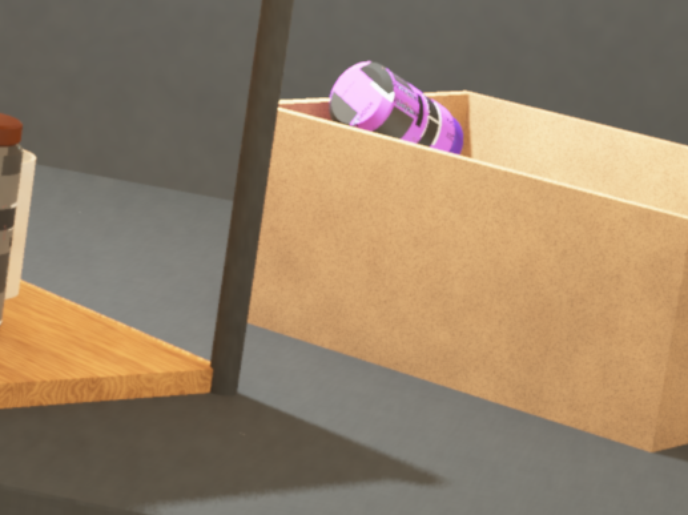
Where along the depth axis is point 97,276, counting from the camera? 2.36 meters
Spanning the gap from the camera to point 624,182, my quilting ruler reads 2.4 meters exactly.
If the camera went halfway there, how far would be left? 1.2 meters
